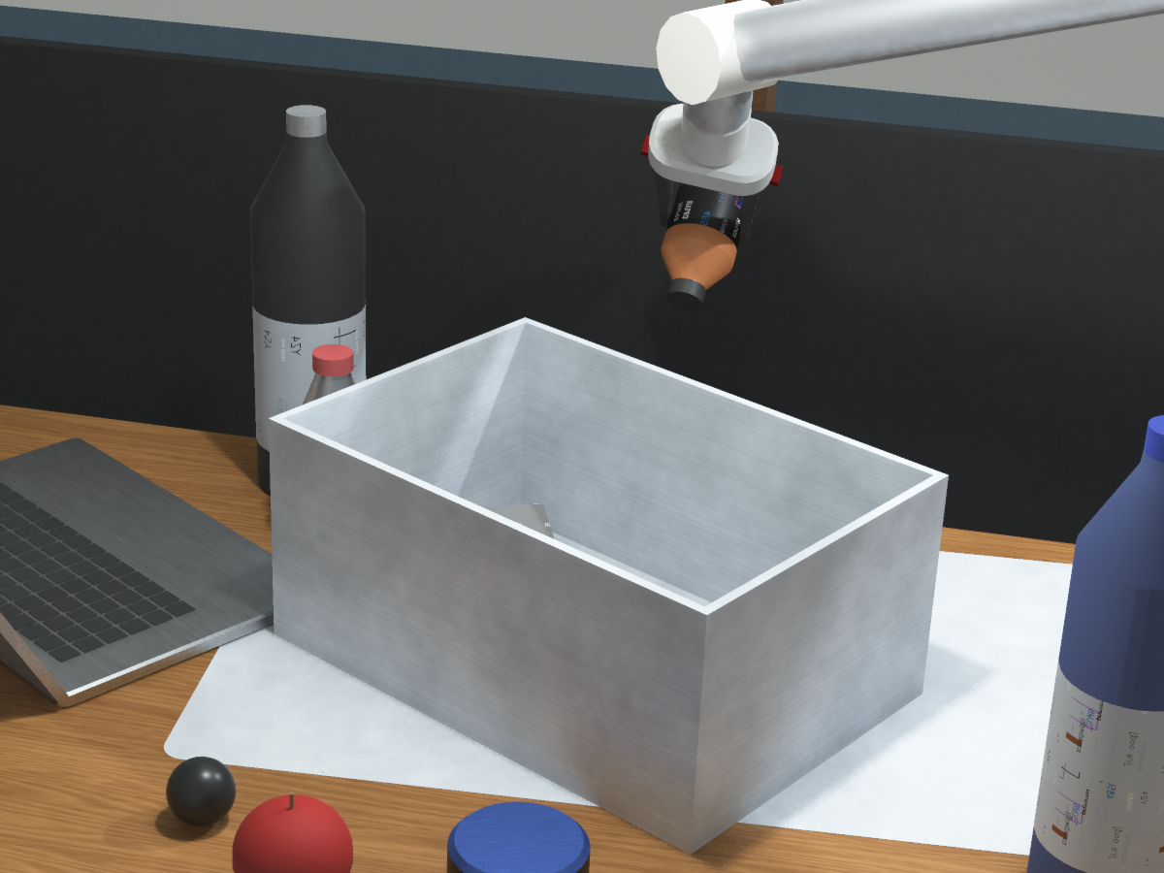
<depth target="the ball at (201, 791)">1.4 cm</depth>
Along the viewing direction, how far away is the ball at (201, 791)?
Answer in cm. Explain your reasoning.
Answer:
1.4 cm can't be right, so I'll go by the picture.
Physical size ≈ 4.2 cm
Edge pixels: (166, 791), (235, 791)
Size in the image = 235 - 166 = 69 px
Focal length ≈ 2240 px
Depth = focal length × physical size / size in the image = 2240 × 4.2 / 69 = 136.3 cm
